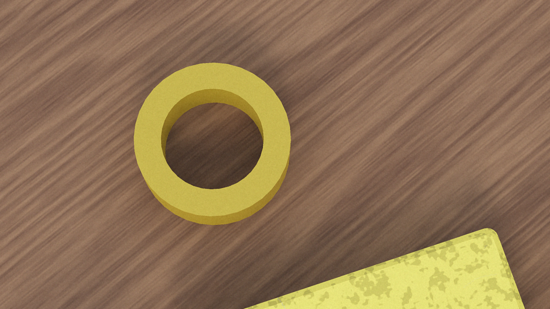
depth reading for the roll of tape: 0.45 m
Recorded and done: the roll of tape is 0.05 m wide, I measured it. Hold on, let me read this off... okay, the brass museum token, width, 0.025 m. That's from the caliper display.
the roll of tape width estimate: 0.05 m
